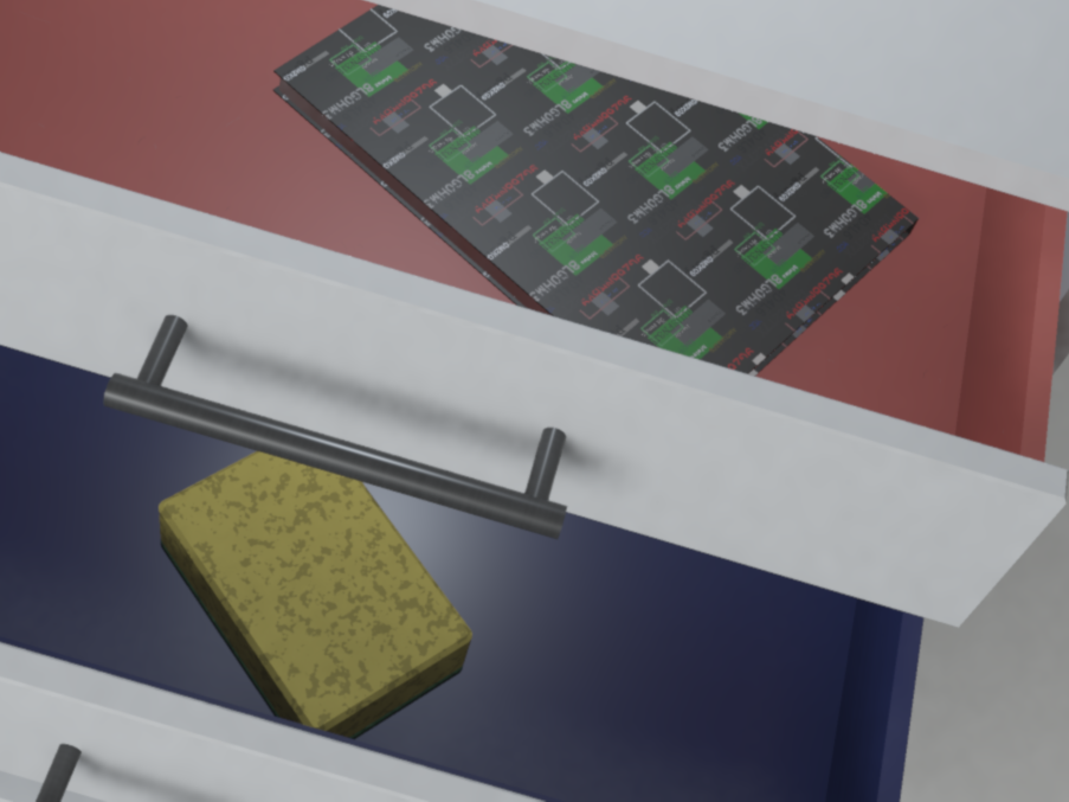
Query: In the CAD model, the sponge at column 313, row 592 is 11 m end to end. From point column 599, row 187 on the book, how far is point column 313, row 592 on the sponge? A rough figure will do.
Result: Approximately 19 cm.
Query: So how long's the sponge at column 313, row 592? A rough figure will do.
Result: Roughly 11 cm. The 11 m figure must have the wrong number or unit.
